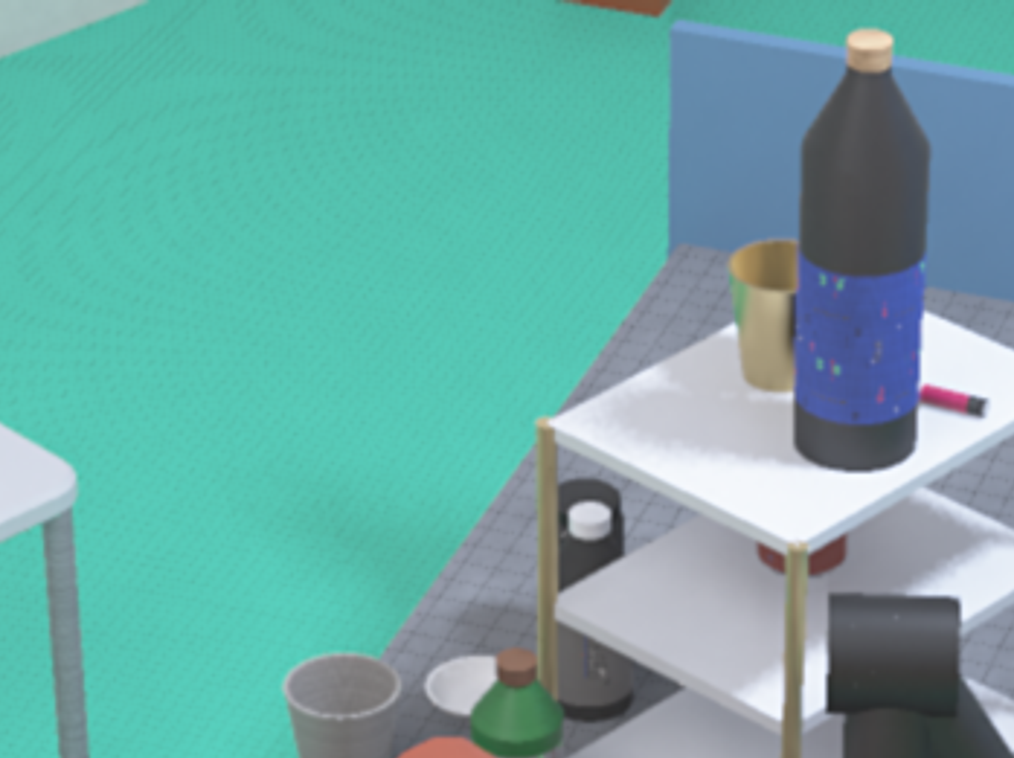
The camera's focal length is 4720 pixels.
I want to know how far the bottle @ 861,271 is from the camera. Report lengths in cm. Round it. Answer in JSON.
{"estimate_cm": 320}
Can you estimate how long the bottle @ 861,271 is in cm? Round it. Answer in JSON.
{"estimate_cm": 32}
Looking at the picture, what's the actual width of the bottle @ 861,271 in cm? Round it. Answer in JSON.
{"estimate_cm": 8}
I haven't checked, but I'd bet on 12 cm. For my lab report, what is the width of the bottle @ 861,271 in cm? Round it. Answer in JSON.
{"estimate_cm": 8}
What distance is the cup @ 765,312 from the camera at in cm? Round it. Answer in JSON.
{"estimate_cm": 333}
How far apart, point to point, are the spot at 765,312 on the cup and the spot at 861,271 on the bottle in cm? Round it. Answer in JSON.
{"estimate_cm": 15}
